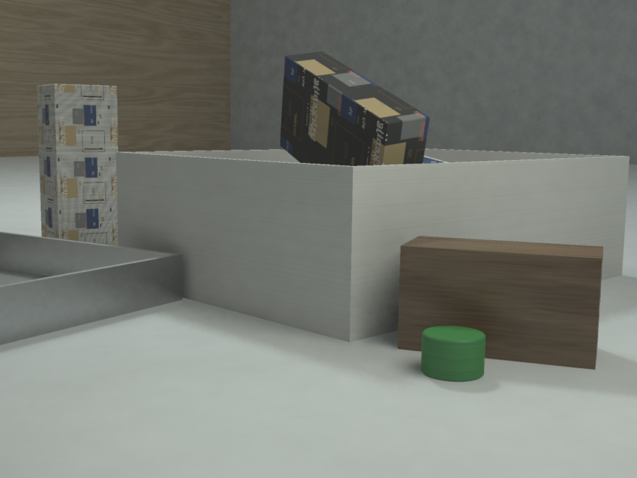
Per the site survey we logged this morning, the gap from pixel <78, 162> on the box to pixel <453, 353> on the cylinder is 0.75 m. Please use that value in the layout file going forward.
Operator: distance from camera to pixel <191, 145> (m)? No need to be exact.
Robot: 5.57 m
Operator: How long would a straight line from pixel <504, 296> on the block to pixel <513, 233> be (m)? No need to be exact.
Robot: 0.23 m
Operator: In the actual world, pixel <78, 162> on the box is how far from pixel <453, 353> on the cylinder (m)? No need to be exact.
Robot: 0.75 m
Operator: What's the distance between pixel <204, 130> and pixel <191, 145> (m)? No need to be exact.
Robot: 0.17 m
